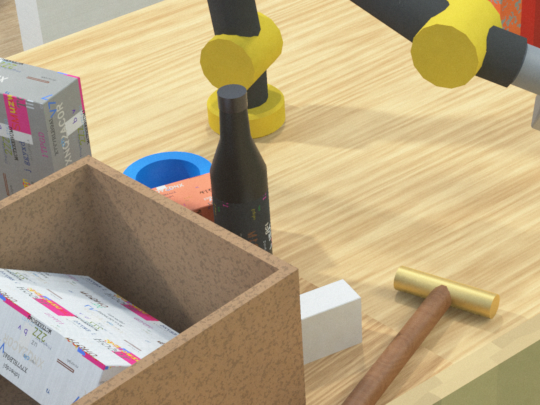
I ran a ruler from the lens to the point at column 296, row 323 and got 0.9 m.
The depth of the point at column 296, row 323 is 0.9 m.
